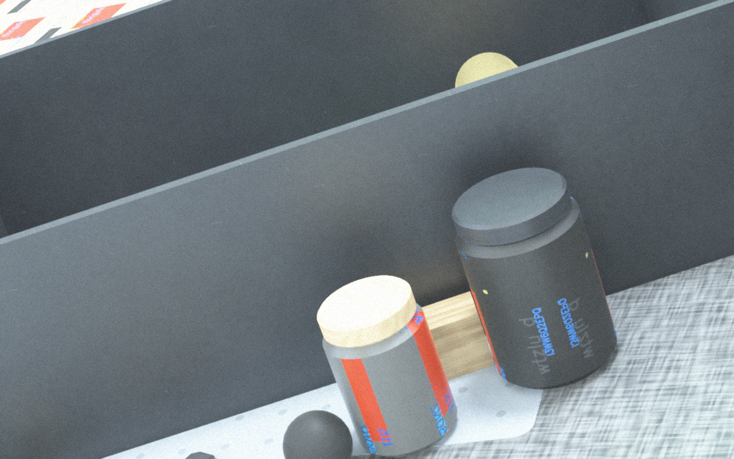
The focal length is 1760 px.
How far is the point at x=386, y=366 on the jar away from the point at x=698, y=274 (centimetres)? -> 24cm or so.
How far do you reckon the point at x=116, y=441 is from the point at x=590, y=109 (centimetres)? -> Around 38.3cm.
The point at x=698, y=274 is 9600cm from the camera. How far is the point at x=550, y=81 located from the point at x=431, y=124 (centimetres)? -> approx 7.8cm
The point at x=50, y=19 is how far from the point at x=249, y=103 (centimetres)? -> roughly 406.8cm
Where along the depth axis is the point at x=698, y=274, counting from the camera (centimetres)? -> Roughly 114.8cm. The 9600cm figure must have the wrong number or unit.
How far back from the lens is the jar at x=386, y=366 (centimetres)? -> Somewhere near 103.3cm.
